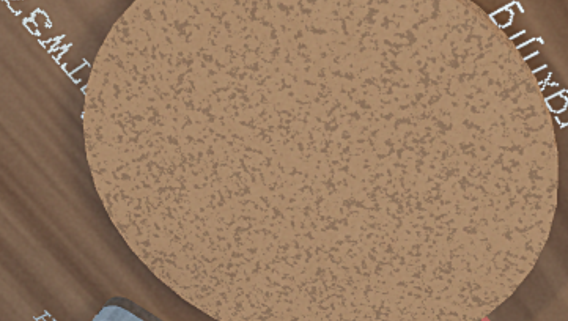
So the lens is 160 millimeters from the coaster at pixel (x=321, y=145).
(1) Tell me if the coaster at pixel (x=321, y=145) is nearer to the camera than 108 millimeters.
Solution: no
